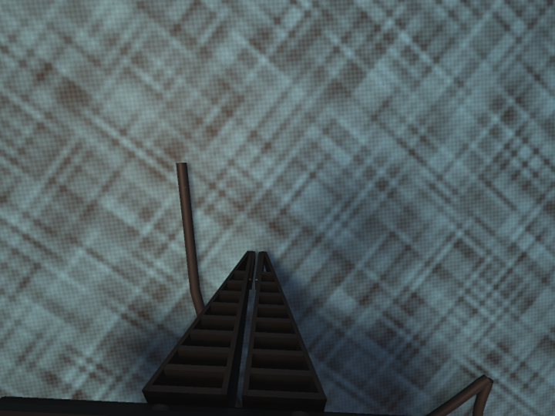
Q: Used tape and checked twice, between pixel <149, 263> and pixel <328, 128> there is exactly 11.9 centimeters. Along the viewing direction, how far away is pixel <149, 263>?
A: It's 15.6 centimeters away.
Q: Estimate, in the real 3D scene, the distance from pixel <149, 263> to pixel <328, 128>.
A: It's 11.9 centimeters.
